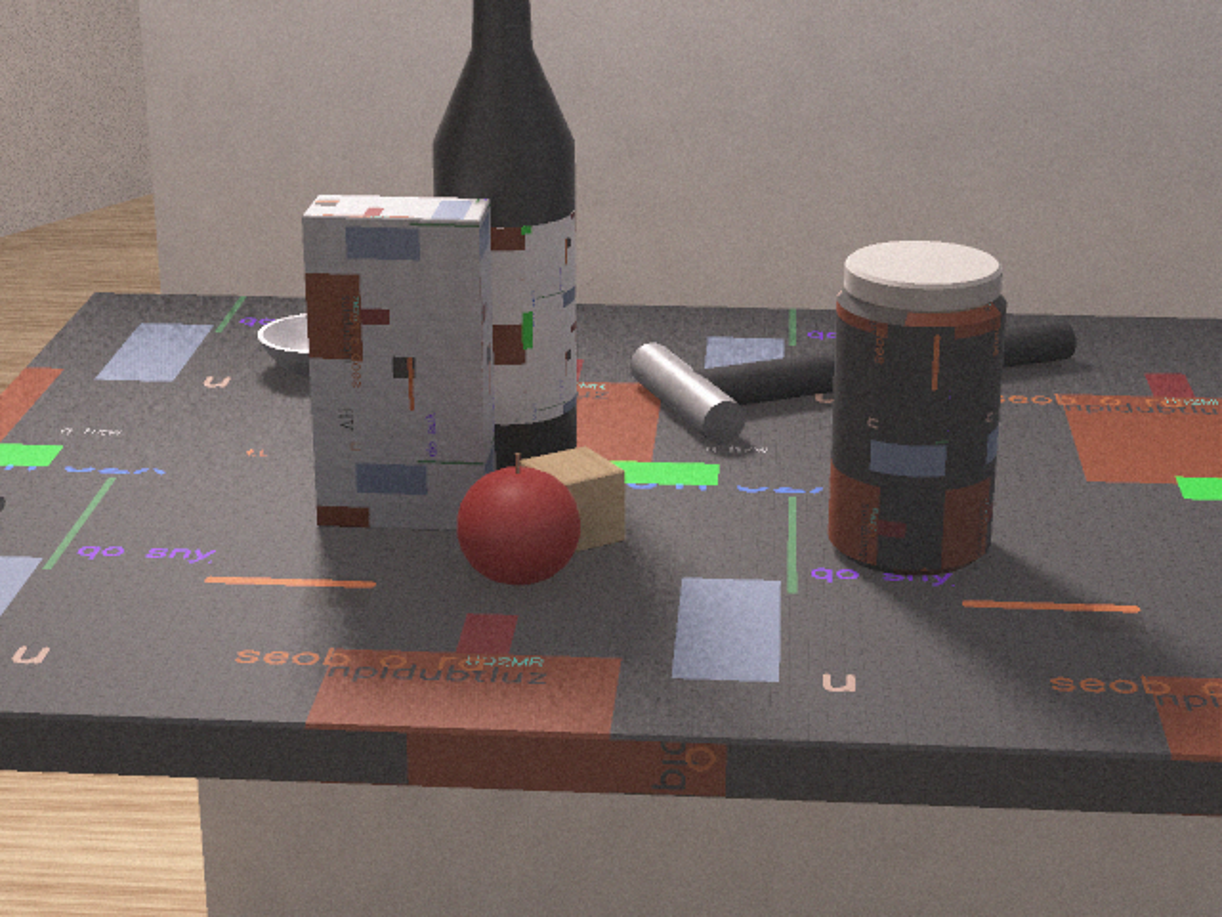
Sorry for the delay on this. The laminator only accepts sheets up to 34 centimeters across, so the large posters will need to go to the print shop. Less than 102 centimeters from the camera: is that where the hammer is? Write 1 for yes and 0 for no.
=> 0
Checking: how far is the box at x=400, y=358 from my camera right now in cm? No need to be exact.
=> The box at x=400, y=358 sits 118 centimeters from the camera.
